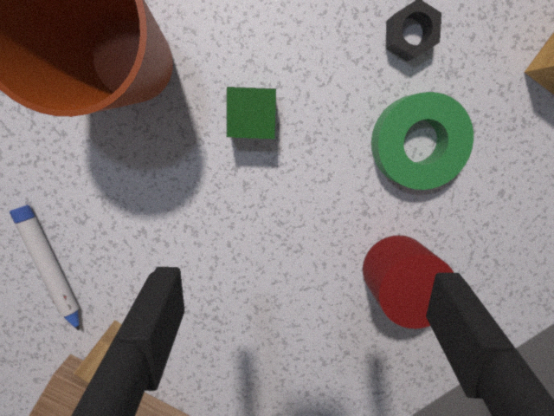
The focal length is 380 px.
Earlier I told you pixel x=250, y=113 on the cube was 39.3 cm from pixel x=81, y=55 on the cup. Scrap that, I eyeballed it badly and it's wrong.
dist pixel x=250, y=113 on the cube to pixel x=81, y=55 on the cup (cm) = 11.9
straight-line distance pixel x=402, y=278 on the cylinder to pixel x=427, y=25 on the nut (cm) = 17.5
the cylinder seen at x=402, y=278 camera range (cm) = 25.9
